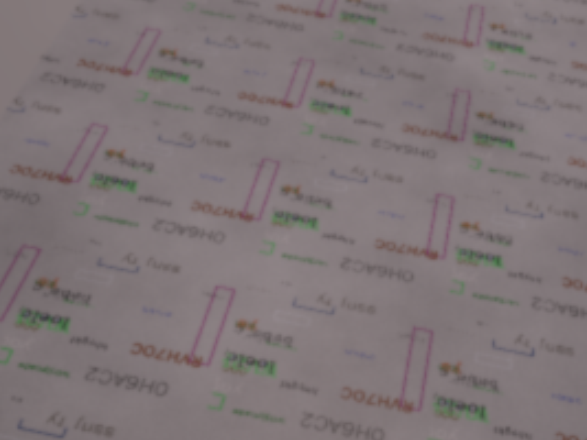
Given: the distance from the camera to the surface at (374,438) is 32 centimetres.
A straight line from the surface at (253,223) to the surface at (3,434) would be 11 centimetres long.
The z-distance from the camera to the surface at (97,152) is 39.8 centimetres.
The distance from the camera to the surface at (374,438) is 32 centimetres.
